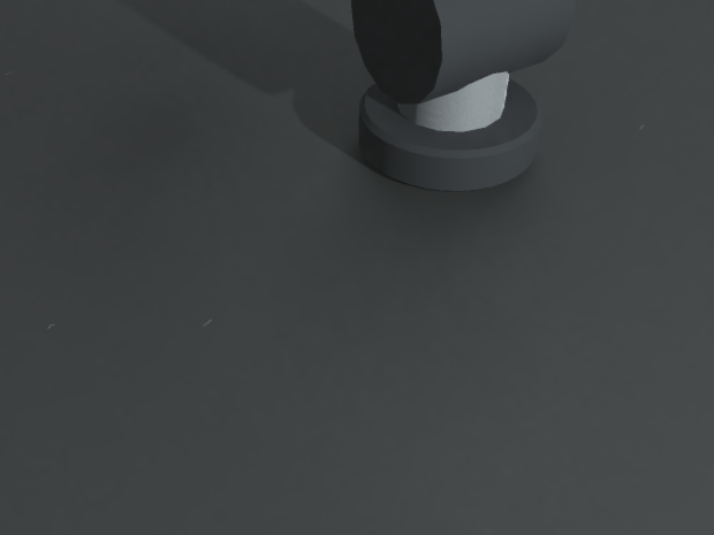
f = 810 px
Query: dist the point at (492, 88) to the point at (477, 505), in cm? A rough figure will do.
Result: 29 cm
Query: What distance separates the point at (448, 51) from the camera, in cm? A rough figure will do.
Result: 50 cm
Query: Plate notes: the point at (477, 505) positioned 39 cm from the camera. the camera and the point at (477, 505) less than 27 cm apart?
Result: no
